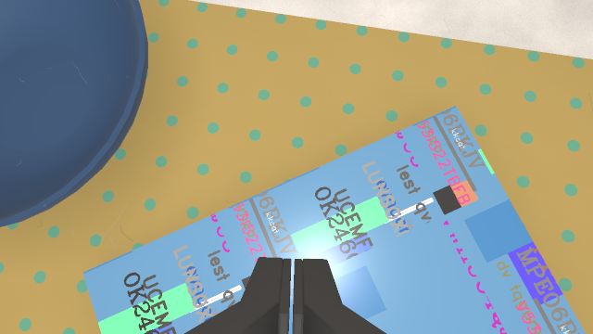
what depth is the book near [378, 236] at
Approx. 0.207 meters.
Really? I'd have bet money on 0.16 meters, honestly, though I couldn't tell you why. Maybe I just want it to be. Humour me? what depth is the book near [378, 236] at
Approx. 0.207 meters.
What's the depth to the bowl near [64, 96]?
Approx. 0.244 meters.
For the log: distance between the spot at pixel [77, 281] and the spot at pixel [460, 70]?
Approx. 0.247 meters.
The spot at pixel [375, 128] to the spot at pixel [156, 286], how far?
Approx. 0.145 meters.
